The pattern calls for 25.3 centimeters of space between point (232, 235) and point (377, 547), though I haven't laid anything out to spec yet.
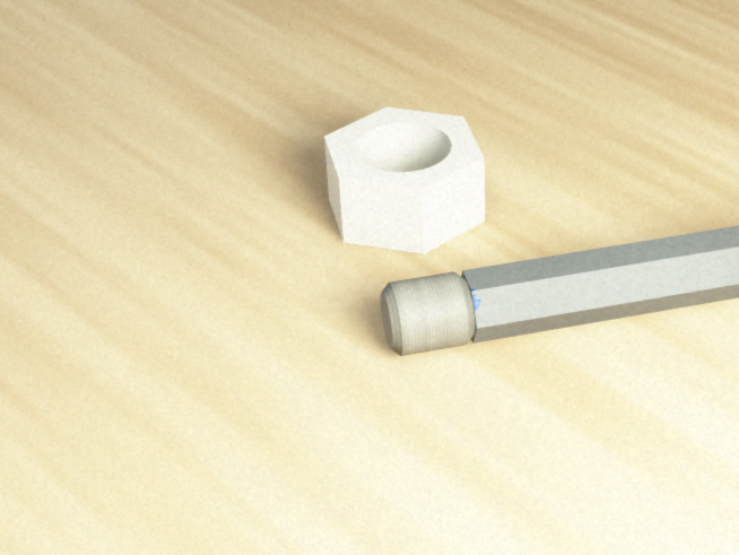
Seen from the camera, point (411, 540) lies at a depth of 18.8 centimeters.
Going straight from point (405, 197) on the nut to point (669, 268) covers 3.6 centimeters.
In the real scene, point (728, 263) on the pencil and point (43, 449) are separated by 8.4 centimeters, point to point.
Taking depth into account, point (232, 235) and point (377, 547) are 6.4 centimeters apart.
